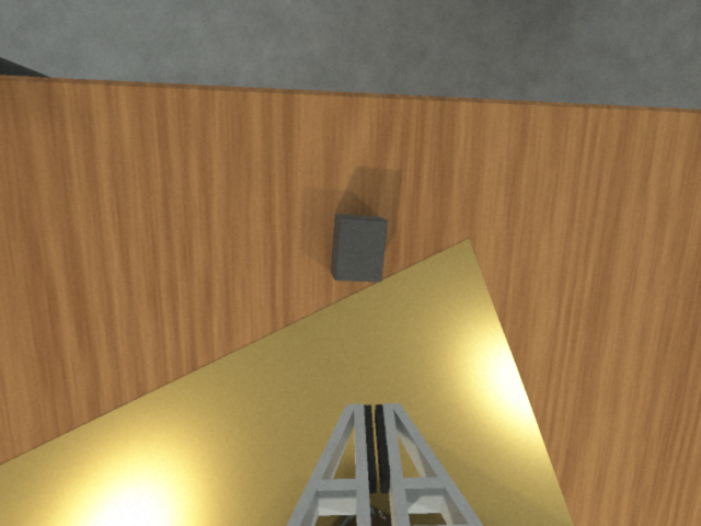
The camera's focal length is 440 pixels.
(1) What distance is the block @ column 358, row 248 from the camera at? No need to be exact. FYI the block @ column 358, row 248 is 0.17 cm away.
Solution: I think there's been a mix-up: it looks like 0.17 m, not 0.17 cm.
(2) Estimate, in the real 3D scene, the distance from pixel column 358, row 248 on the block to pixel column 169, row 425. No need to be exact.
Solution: 0.11 m.
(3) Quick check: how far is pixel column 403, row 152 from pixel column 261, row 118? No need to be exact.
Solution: 0.06 m.
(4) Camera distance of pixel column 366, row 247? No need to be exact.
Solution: 0.17 m.
